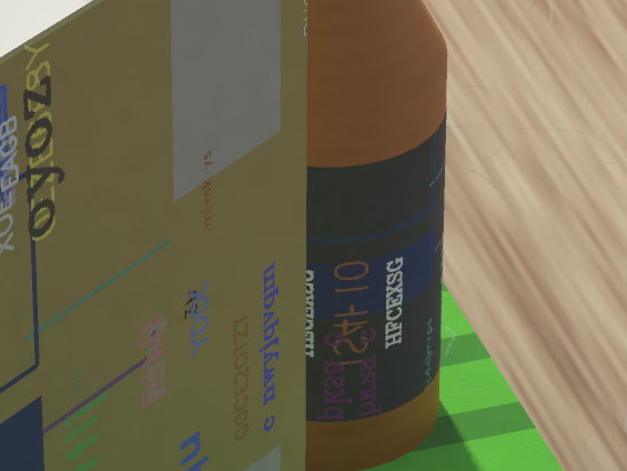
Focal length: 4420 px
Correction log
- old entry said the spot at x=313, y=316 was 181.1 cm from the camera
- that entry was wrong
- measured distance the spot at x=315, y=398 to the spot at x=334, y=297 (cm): 2.9
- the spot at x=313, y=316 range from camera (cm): 102.2
